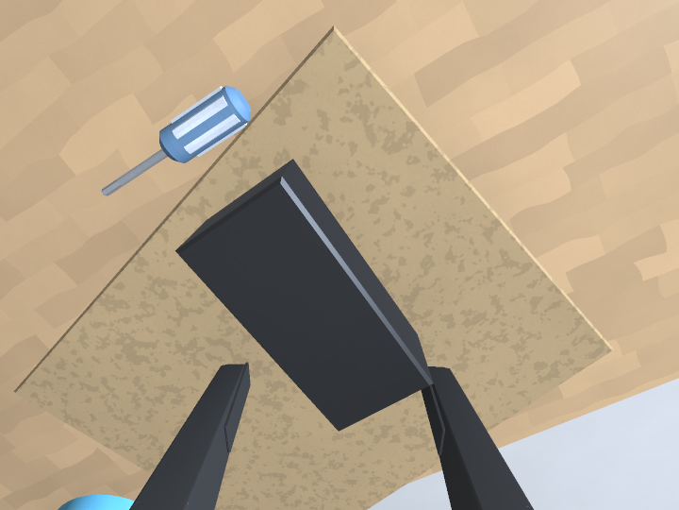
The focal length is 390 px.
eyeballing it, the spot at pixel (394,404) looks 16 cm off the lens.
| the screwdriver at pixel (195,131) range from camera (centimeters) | 17 |
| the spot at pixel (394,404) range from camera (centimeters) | 13 |
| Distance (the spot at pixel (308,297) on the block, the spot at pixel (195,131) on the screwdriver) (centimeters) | 11 |
